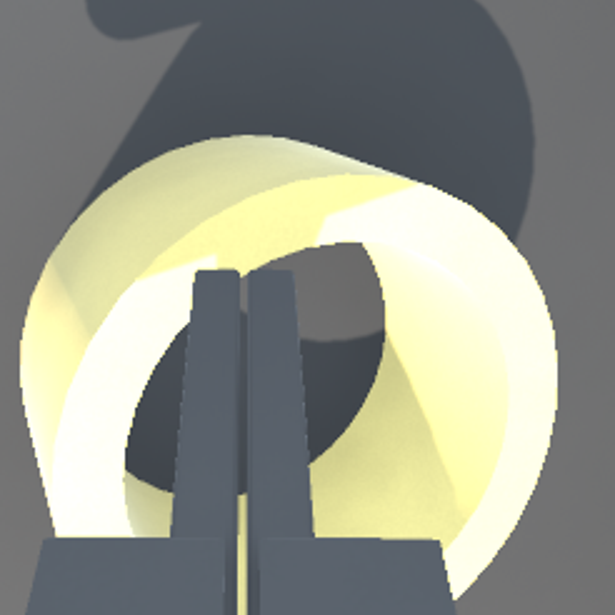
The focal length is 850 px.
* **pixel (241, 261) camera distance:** 13.6 cm
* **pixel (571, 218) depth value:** 22.5 cm
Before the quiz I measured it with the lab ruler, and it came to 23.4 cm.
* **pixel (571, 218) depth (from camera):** 23.4 cm
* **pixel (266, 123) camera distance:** 18.9 cm
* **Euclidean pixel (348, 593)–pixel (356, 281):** 13.9 cm
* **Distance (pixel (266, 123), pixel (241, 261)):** 5.8 cm
